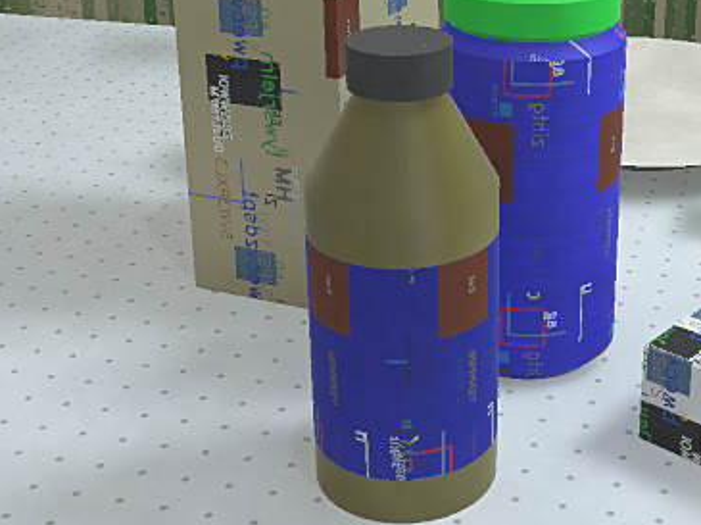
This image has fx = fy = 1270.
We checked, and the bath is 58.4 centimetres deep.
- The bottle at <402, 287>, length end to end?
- 14.4 centimetres
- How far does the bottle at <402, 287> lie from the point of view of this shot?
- 34.4 centimetres
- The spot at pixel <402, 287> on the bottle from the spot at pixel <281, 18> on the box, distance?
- 14.5 centimetres
